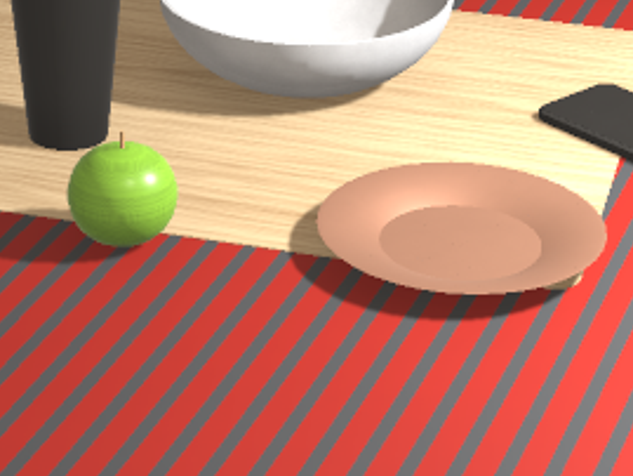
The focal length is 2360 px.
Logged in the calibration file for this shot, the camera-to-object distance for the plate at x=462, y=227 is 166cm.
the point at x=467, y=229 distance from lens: 166cm
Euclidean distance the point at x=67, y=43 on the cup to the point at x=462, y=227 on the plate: 32cm
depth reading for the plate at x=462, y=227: 166cm
